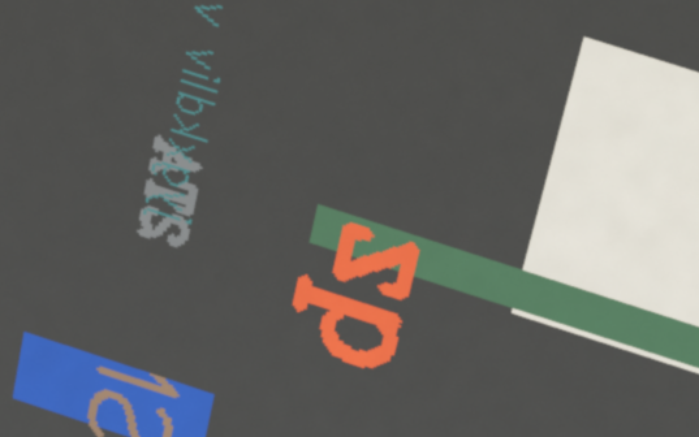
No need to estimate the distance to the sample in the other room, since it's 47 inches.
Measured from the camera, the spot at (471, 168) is 14 inches away.
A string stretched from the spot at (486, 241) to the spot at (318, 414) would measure 1 inch.
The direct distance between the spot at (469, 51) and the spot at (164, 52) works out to 1 inch.
